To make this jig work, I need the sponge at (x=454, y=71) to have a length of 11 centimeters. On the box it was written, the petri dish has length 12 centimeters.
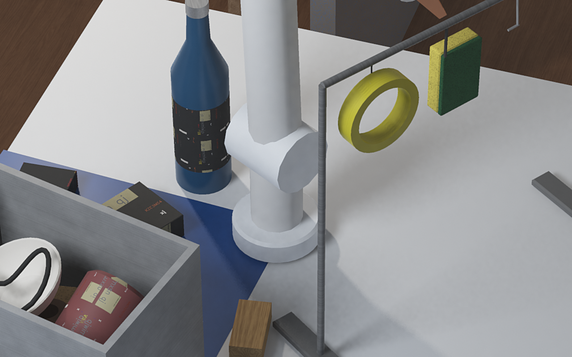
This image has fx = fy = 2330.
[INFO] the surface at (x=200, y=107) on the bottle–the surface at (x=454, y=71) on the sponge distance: 42 centimeters
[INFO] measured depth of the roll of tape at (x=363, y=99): 262 centimeters
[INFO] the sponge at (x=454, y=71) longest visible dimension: 10 centimeters
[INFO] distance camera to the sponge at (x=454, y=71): 273 centimeters
